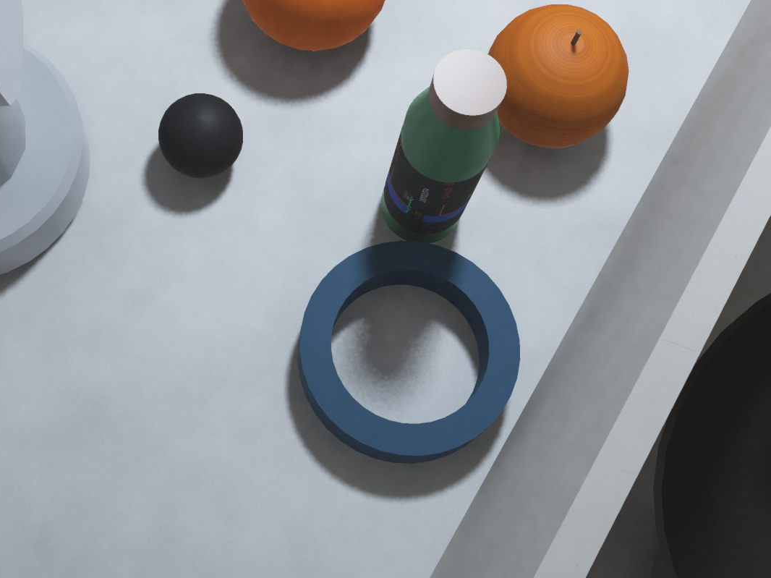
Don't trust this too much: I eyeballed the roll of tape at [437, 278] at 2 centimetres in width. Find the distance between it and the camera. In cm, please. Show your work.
Actual size ~ 10.5 cm
Opposite edges: (328, 273), (485, 429)
Size in pixels = sqrt((485 - 328)**2 + (429 - 273)**2) = 221 px
Focal length ~ 1090 px
Distance = focal length * actual size / size in pixels = 1090 * 10.5 / 221 = 51.8 cm
